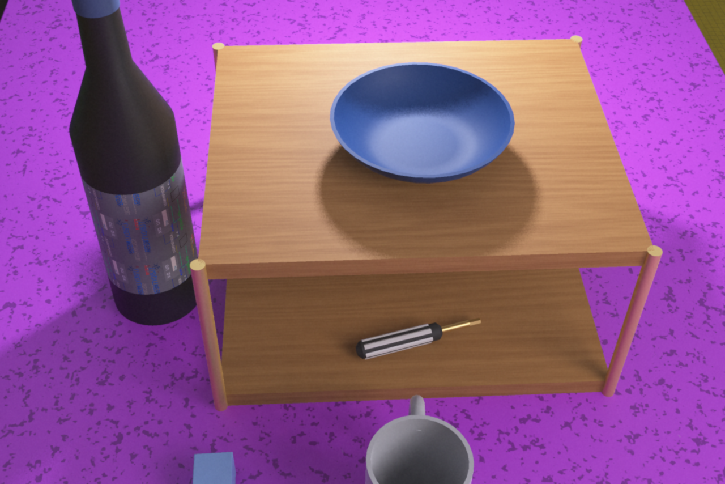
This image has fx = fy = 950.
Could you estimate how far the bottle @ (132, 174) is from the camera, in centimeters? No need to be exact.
68
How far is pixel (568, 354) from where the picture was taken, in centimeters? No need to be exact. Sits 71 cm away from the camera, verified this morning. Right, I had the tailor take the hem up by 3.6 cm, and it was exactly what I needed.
71
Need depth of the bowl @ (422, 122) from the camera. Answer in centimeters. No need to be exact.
68
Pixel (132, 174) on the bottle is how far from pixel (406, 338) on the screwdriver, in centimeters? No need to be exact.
23
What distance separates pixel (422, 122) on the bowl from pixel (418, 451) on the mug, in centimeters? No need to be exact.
23
